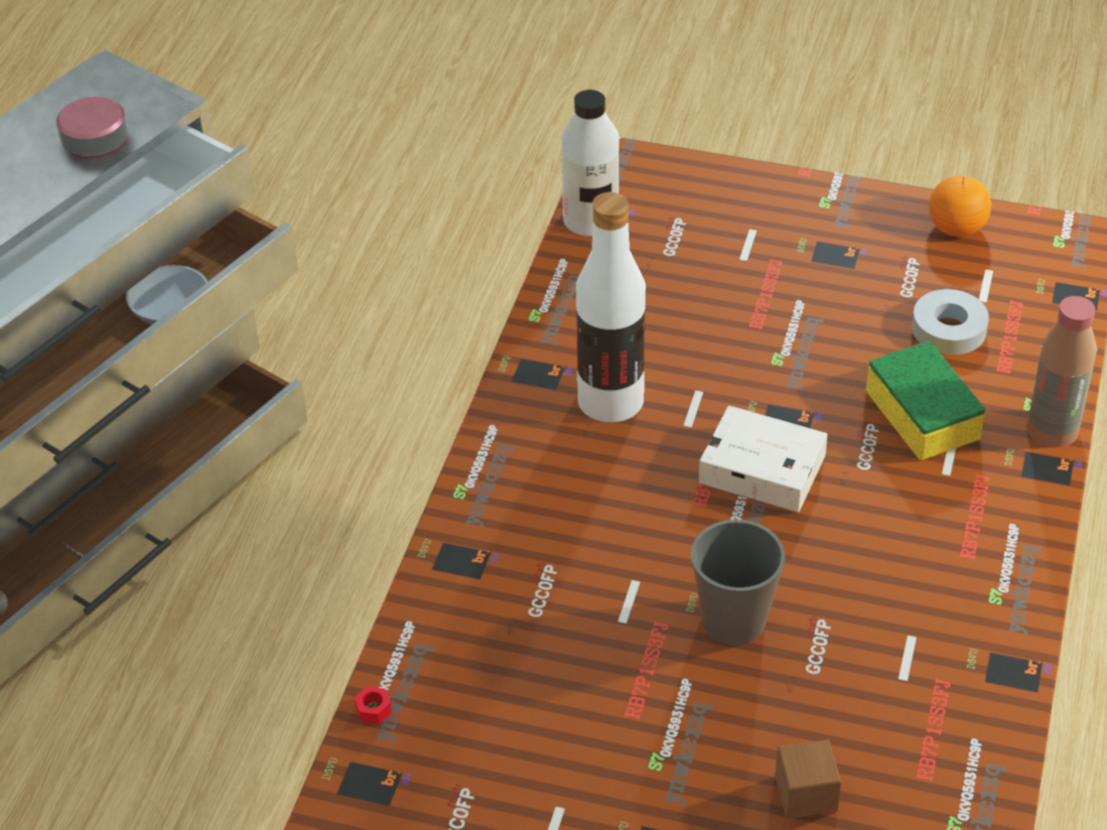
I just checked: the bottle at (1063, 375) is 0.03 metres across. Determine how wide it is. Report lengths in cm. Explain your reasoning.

Real size ≈ 3.0 cm (as stated)
Answer: 3.0 cm
